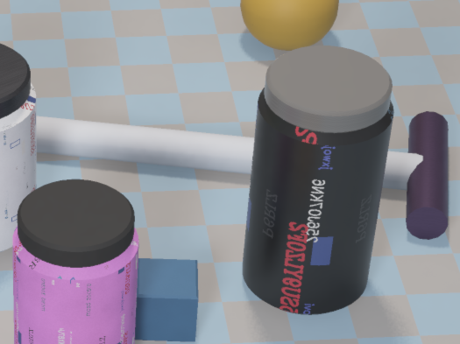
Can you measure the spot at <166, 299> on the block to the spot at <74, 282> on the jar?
Around 88 millimeters.

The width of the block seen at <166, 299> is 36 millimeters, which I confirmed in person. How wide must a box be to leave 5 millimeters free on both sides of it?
Going by the figure you gave, it's 46 millimeters.

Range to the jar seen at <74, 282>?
Depth: 979 millimeters.

